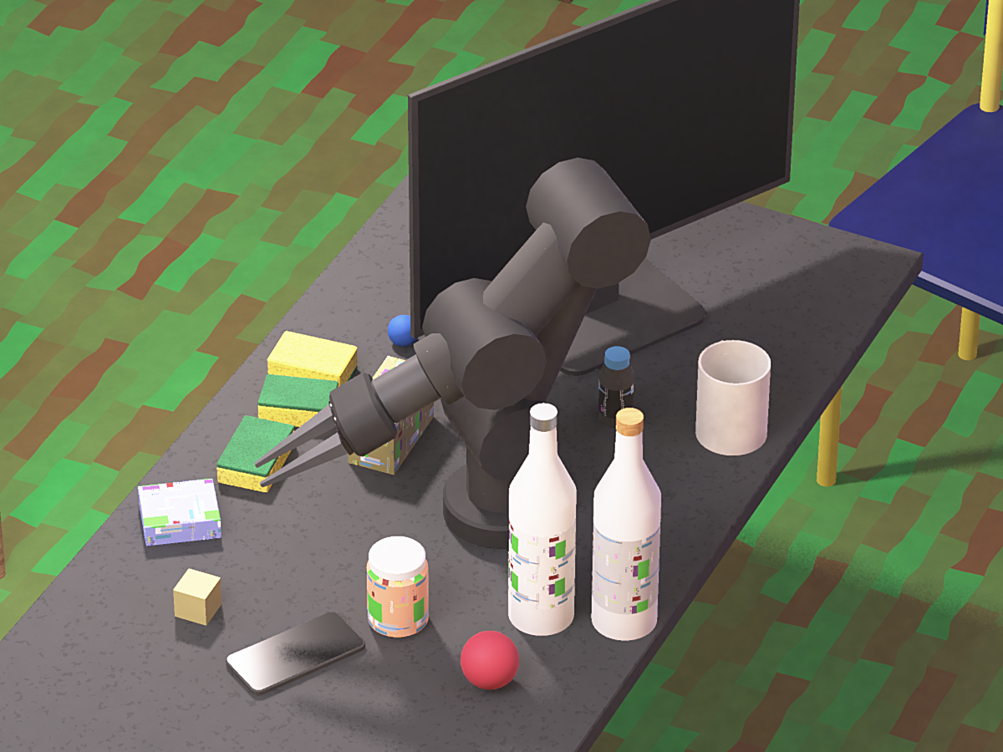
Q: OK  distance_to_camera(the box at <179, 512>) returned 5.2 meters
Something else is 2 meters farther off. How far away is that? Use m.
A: That would be 7.2 meters.
